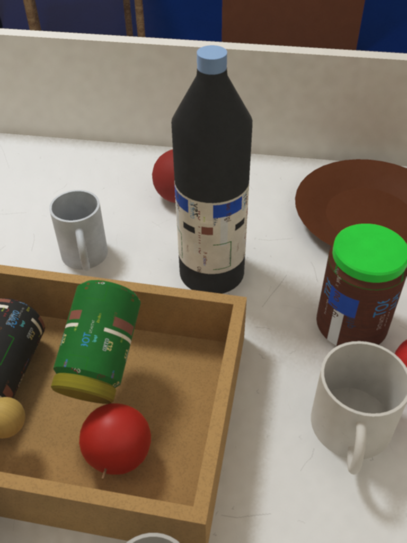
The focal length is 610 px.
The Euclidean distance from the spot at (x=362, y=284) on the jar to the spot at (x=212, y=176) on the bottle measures 19.7 cm.
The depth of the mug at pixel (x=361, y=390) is 68.5 cm.
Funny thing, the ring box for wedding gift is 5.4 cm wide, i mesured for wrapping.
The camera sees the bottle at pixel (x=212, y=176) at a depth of 65.4 cm.
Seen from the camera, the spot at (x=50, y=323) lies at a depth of 75.8 cm.
